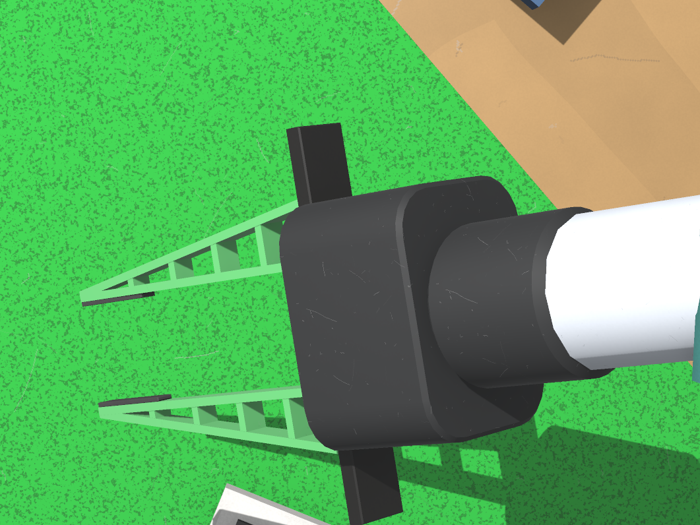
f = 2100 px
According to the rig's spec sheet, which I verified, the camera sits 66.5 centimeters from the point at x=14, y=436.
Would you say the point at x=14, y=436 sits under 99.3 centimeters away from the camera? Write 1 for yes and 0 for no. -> 1
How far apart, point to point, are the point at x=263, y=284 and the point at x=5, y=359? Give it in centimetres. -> 8.5 centimeters
